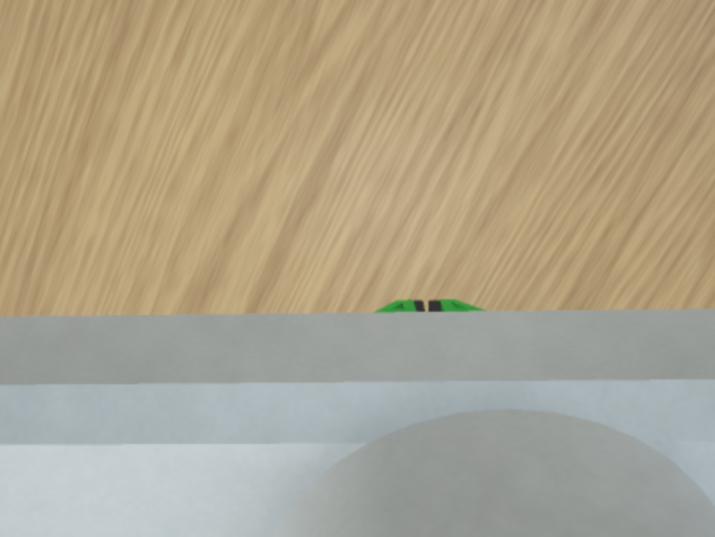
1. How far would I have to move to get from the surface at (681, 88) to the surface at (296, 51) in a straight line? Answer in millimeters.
132
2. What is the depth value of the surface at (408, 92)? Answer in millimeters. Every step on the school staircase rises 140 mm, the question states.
227
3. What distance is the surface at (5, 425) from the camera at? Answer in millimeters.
67
